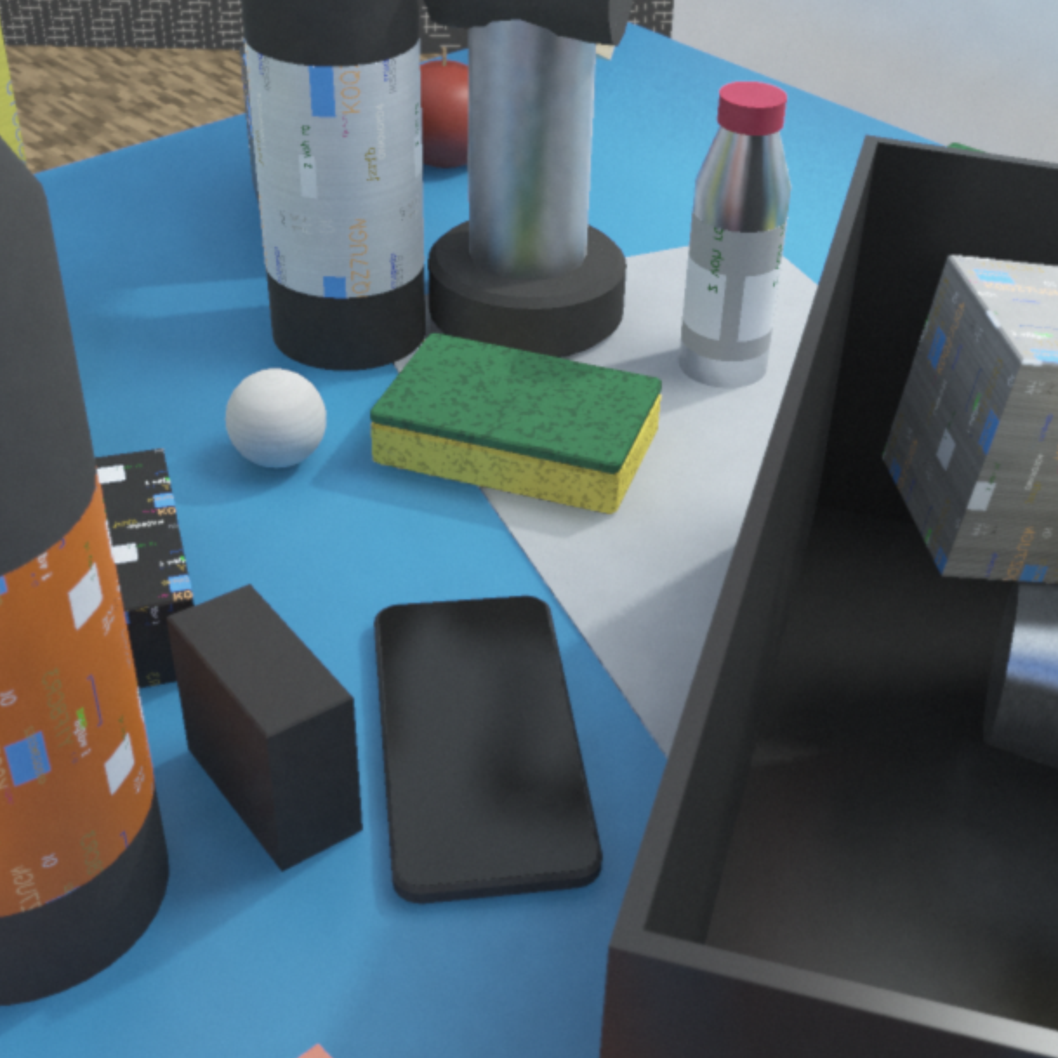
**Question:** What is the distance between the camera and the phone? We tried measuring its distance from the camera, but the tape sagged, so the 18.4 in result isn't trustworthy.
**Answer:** 20.9 in

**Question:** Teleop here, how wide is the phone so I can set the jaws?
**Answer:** 2.6 in

